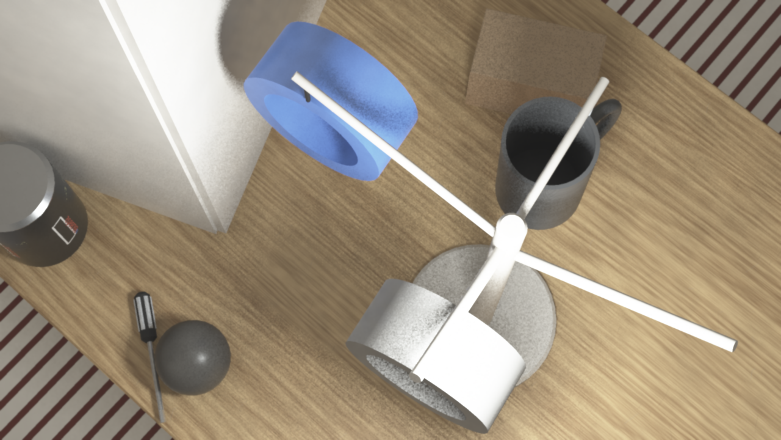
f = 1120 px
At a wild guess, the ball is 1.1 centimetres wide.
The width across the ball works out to 5.9 centimetres.
